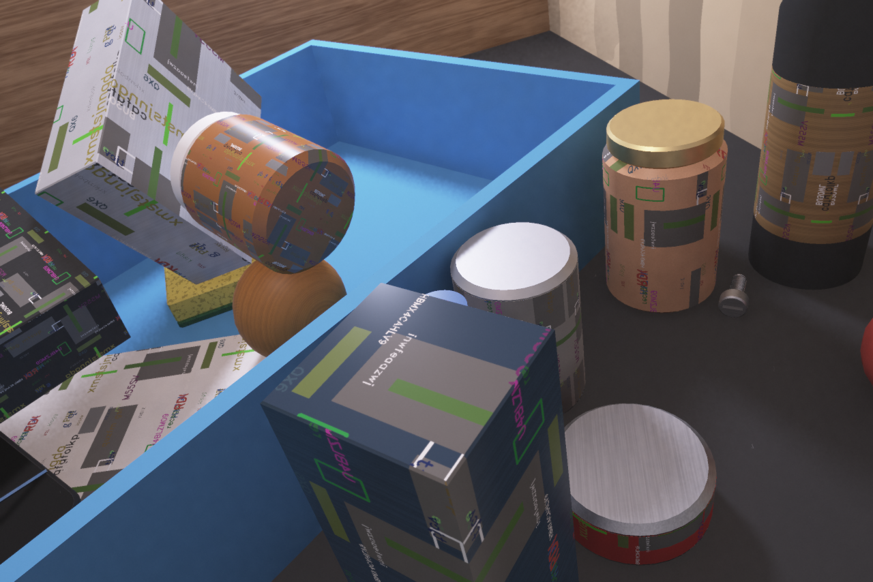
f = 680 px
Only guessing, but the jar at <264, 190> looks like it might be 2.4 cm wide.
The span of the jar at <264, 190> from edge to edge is 8.1 cm.
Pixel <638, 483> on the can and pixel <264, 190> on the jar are 26.5 cm apart.
